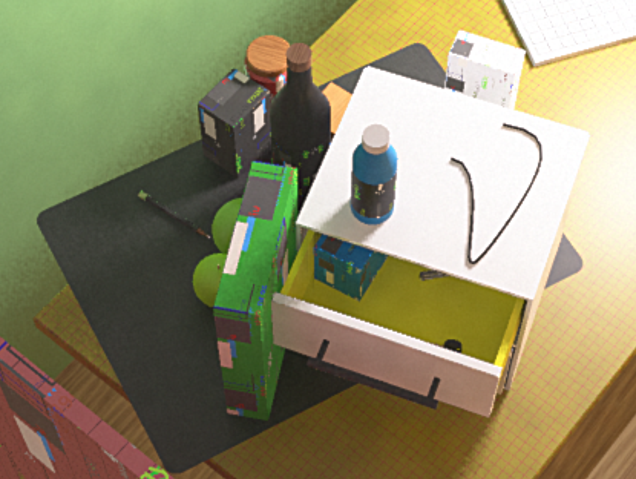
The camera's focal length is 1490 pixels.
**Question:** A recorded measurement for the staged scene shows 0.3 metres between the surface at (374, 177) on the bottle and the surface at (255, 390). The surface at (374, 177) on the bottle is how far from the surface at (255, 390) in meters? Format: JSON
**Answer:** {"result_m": 0.3}

